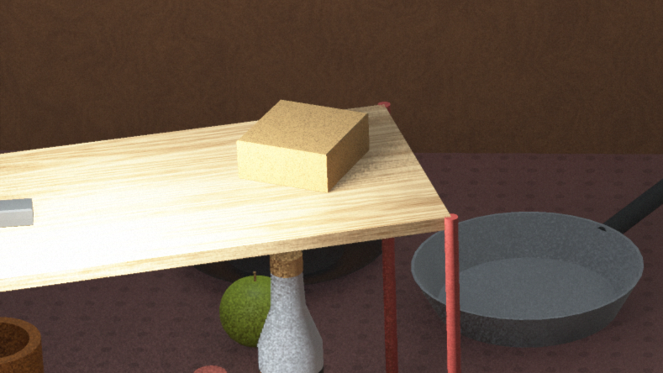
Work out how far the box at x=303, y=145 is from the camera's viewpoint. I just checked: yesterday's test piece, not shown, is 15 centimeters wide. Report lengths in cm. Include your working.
Actual size ≈ 11.5 cm
Edge pixels: (242, 136), (363, 155)
Size in pixels = √((363 − 242)² + (155 − 136)²) = 122 px
Focal length ≈ 3290 px
Depth = focal length × actual size ÷ size in pixels = 3290 × 11.5 ÷ 122 = 310.1 cm
